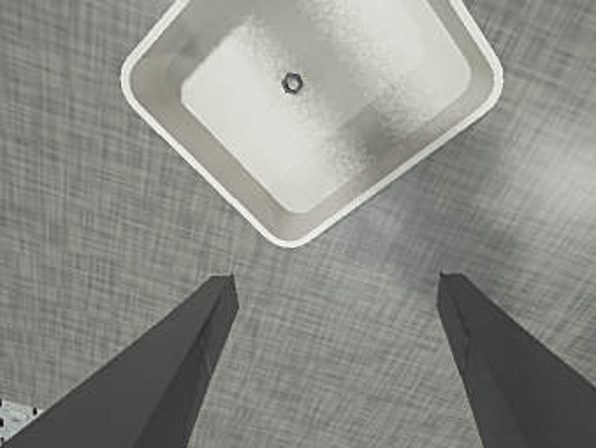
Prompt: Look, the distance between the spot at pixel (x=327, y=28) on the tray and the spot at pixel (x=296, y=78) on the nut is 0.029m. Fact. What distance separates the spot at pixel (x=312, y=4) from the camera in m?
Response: That's 0.167m.

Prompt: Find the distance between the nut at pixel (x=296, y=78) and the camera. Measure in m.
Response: The depth is 0.18m.

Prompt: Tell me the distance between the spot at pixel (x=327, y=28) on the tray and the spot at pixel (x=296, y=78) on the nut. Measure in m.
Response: 0.029m

